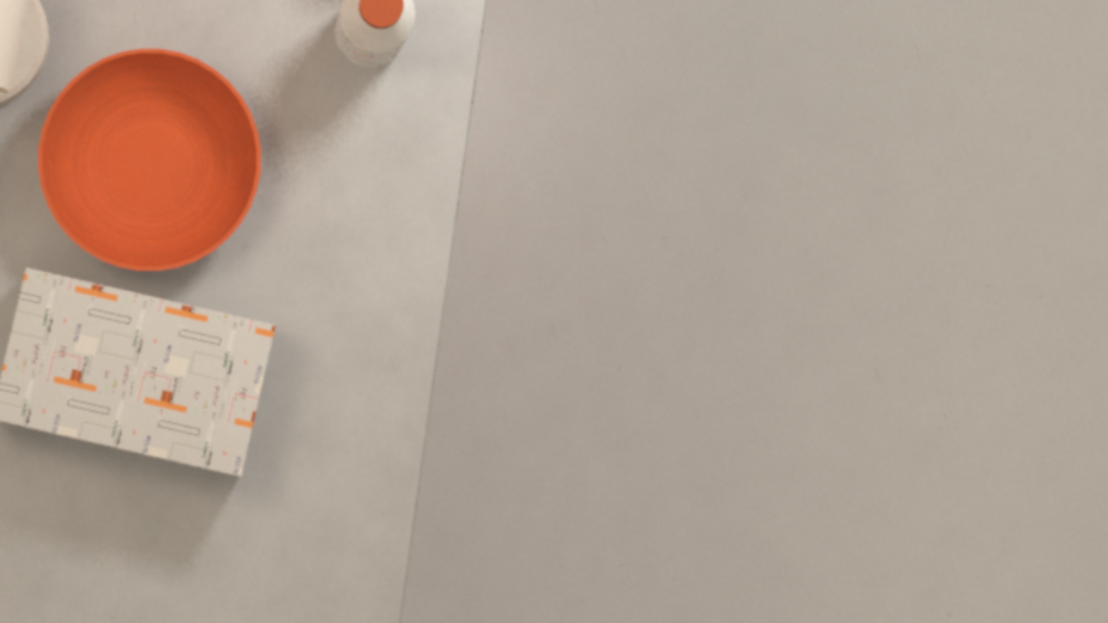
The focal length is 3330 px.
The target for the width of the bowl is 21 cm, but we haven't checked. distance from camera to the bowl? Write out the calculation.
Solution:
Physical span ≈ 15.7 cm
Endpoints: (38, 159), (260, 159)
Apparent span = 260 - 38 = 222 px
Depth = focal length · physical span / apparent span = 3330 · 15.7 / 222 = 235.5 cm
